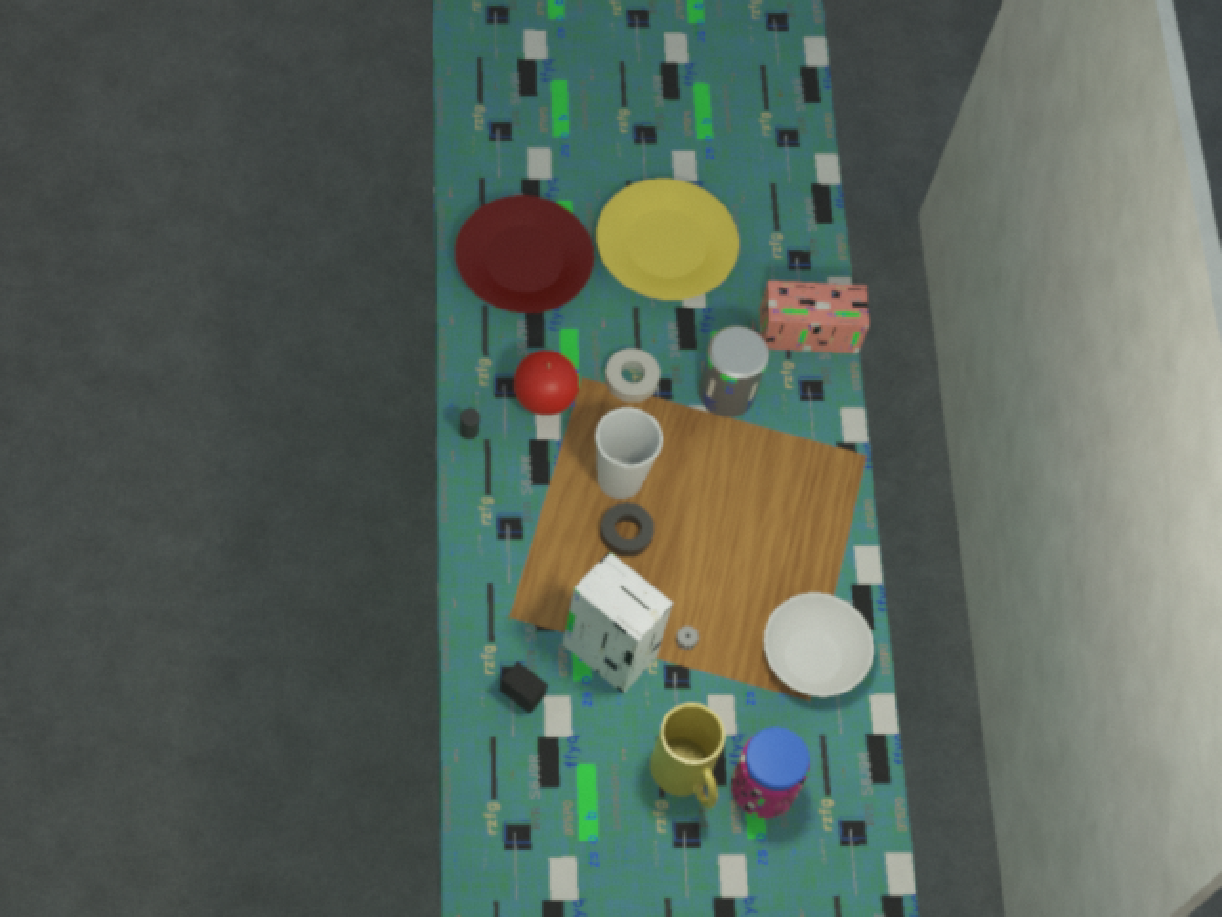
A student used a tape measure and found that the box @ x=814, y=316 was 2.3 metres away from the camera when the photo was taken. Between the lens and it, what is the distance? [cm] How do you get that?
Distance from the camera ≈ 230.0 cm (given)
Answer: 230.0 cm
